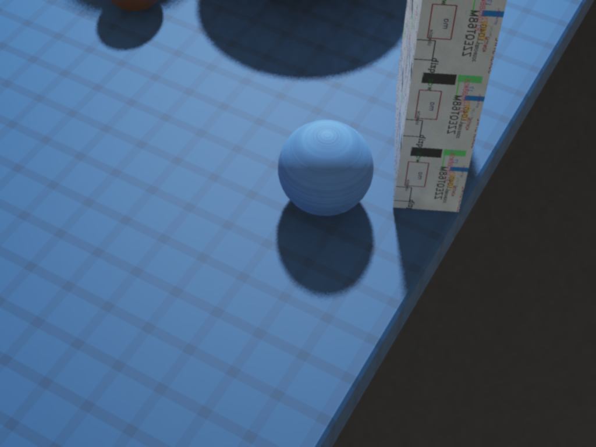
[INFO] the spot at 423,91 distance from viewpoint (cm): 47.5
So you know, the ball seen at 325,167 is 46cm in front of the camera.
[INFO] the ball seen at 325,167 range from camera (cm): 46
